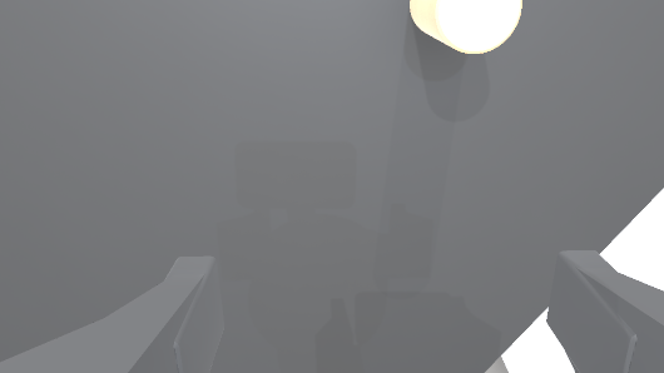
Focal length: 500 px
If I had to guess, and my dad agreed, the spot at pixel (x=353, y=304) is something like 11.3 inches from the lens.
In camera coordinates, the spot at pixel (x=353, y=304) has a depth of 14.6 inches.
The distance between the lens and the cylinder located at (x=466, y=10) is 8.6 inches.
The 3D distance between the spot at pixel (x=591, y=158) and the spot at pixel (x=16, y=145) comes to 14.7 inches.
